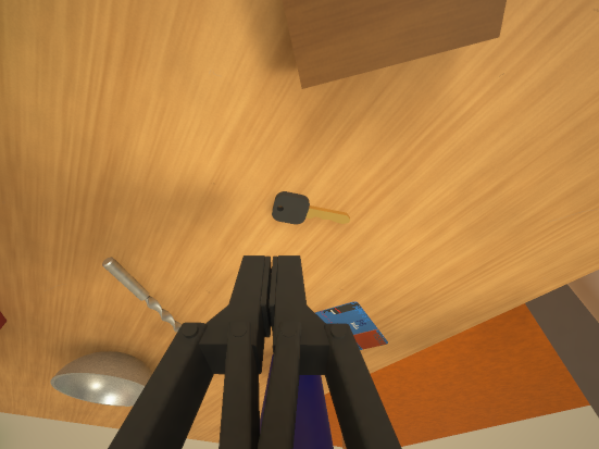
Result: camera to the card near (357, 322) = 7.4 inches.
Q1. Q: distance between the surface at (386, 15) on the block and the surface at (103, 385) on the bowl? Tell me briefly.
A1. Straight line: 12.2 inches.

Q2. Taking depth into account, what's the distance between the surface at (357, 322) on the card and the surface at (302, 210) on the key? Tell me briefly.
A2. 4 inches

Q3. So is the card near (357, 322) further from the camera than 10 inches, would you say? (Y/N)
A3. N

